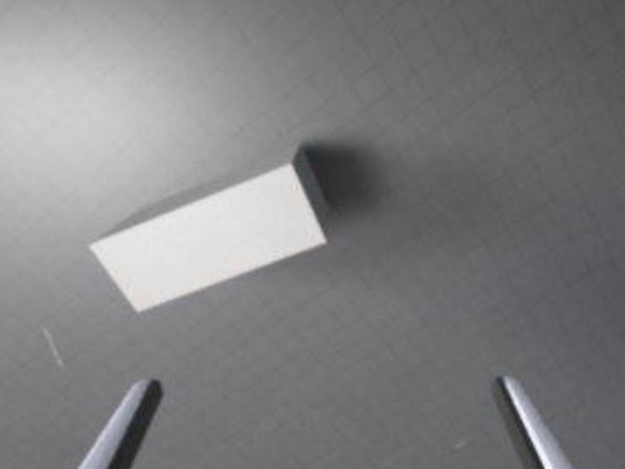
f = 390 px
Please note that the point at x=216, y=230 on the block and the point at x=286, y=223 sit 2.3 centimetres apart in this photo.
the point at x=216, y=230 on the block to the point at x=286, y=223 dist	2.3 centimetres.
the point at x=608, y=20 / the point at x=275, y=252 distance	14.2 centimetres.
